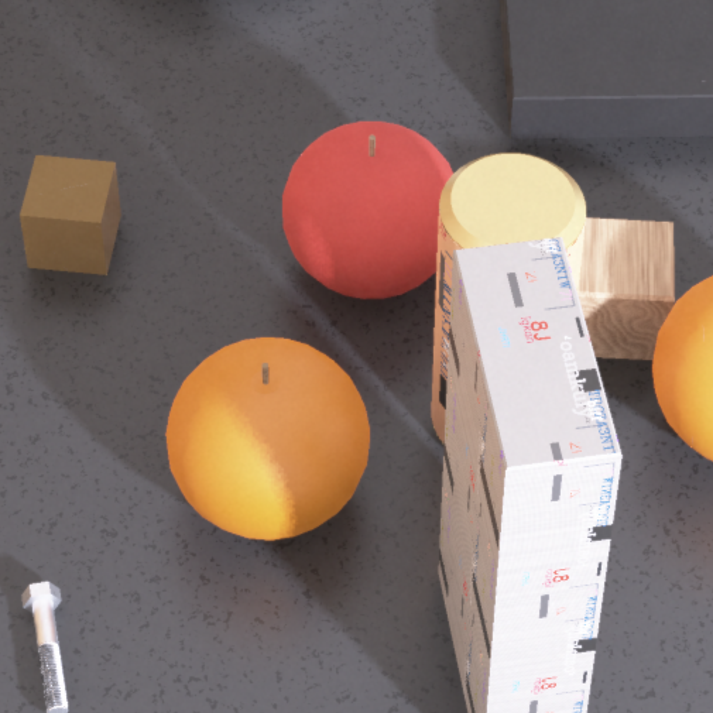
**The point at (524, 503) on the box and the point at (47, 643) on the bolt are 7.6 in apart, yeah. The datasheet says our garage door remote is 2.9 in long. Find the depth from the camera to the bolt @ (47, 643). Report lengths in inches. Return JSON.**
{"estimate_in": 30.5}

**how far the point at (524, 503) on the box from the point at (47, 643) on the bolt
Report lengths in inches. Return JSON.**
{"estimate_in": 7.6}

